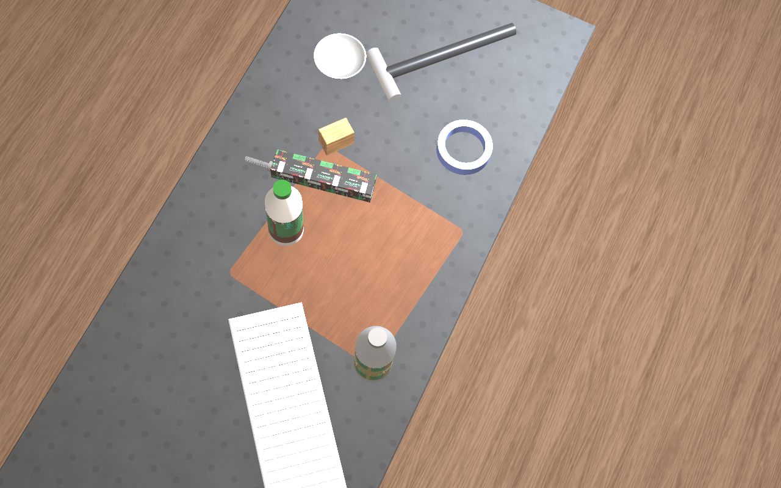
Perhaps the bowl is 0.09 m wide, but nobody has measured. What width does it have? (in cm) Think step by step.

Distance: about 192.1 cm
Opposite edges: (313, 56), (365, 56)
Span in the image = 365 - 313 = 52 px
Focal length: about 990 px
Physical span = distance * span in the image / focal length = 192.1 * 52 / 990 = 10.1 cm
